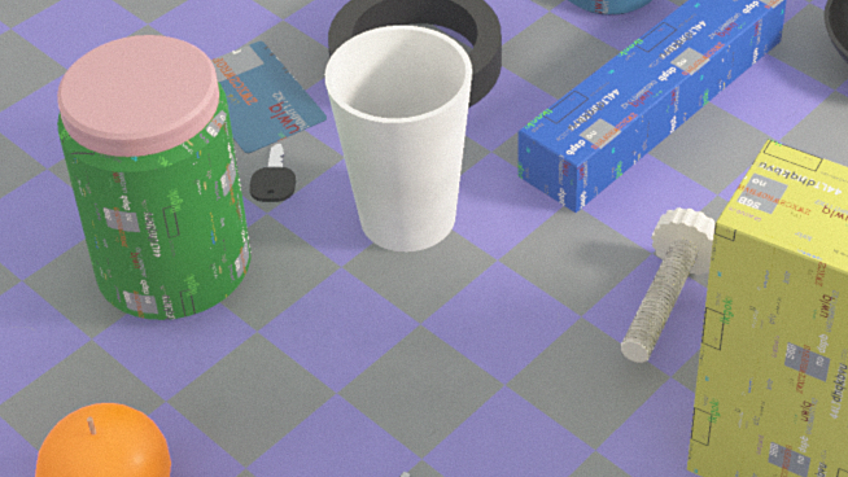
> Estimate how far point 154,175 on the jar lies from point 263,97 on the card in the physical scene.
20.6 cm
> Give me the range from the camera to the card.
98.9 cm
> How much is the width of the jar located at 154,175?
7.9 cm
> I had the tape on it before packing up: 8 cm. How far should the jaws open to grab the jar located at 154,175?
8 cm
